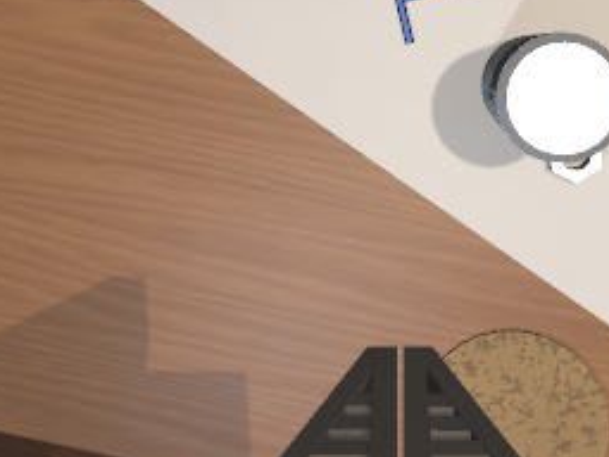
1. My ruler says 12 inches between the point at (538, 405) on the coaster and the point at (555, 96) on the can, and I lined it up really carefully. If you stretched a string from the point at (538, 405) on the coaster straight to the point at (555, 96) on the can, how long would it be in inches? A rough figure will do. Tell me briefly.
Using the given value, 12 inches.
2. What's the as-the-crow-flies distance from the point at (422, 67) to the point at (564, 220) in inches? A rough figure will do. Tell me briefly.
I get 6 inches.
